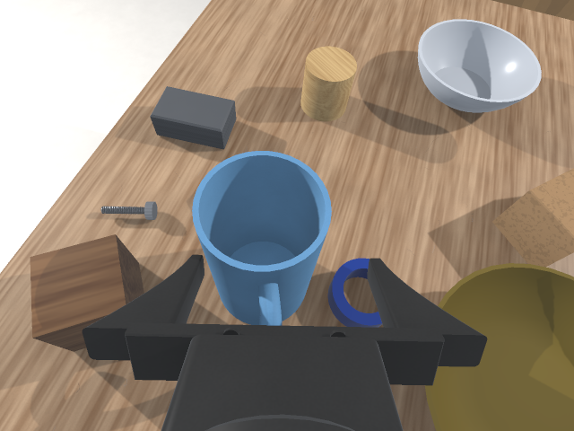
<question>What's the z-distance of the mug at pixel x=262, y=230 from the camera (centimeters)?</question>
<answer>26.7 cm</answer>
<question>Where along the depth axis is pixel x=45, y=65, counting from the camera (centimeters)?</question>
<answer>127.1 cm</answer>
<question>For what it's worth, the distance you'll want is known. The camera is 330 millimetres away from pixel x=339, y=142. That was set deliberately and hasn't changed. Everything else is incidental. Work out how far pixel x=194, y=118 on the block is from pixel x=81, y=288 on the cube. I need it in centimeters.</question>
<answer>15.8 cm</answer>
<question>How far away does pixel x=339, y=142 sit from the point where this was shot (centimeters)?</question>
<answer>33 cm</answer>
